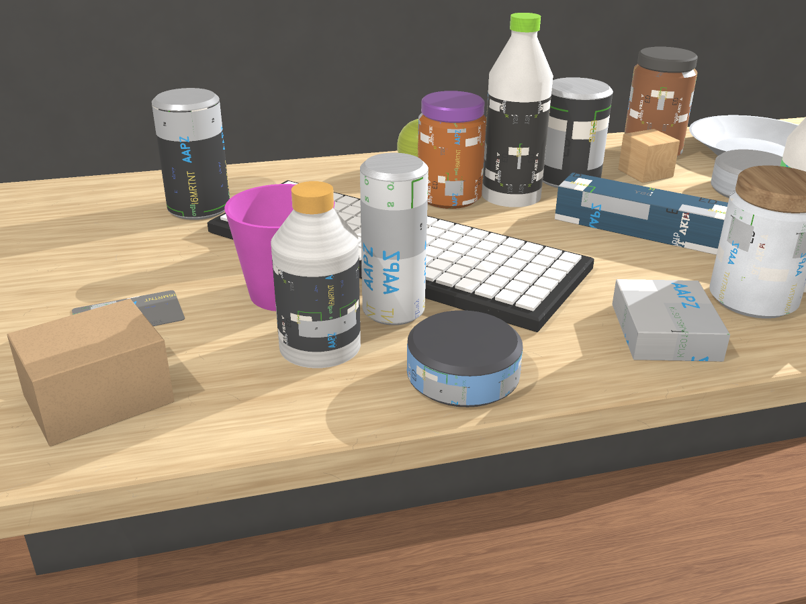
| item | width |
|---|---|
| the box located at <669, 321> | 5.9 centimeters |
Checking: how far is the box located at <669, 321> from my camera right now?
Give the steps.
True size = 5.9 cm, as given
Endpoints: (617, 319), (721, 321)
Apparent size = sqrt((721 - 617)^2 + (321 - 319)^2) = 104 px
Focal length: about 830 px
Distance from the camera = focal length * true size / apparent size = 830 * 5.9 / 104 = 47.1 cm
